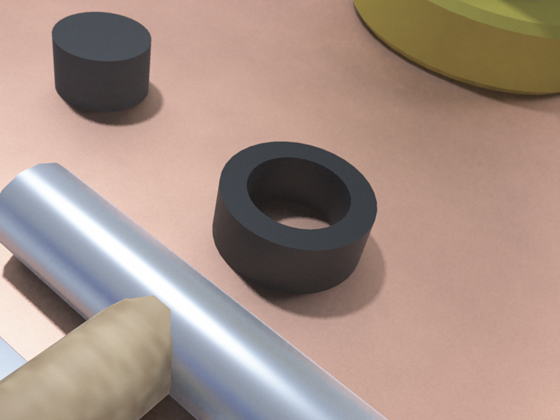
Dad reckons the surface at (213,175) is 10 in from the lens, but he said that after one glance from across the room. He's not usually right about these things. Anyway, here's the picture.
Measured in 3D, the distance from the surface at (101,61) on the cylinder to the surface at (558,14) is 8 in.
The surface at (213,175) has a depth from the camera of 9 in.
